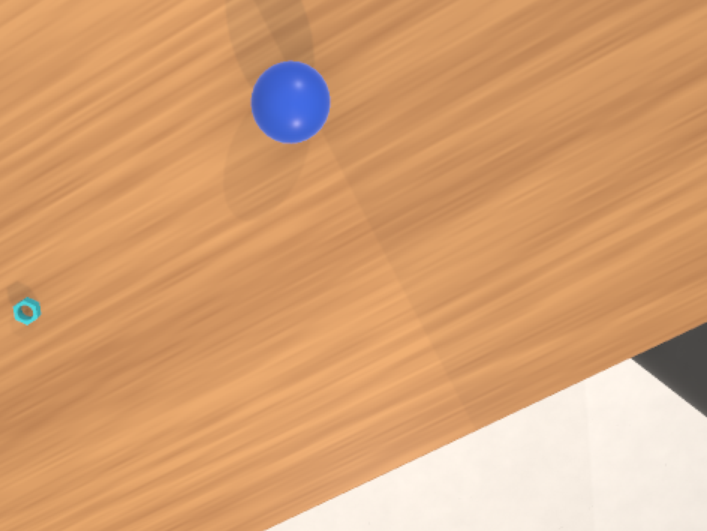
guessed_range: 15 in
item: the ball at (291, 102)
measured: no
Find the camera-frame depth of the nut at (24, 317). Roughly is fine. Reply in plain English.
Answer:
14 in.
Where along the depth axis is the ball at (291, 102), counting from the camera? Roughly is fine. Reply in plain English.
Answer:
About 12 in from the camera.
